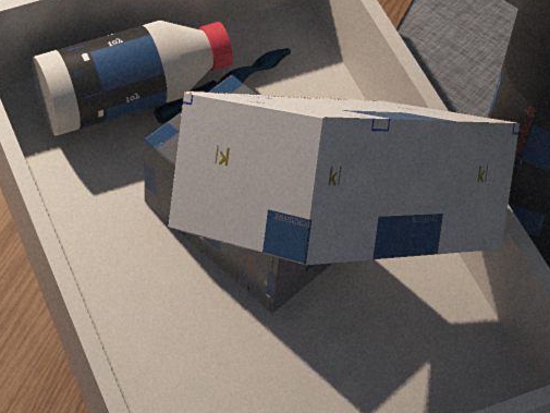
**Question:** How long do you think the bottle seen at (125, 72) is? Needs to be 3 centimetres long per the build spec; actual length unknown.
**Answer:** That's around 12.9 centimetres.

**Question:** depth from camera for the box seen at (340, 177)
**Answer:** Depth: 70.4 centimetres.

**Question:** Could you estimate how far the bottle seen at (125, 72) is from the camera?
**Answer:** The depth is 94.6 centimetres.

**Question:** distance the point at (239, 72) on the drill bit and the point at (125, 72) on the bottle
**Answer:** It comes to 9.3 centimetres.

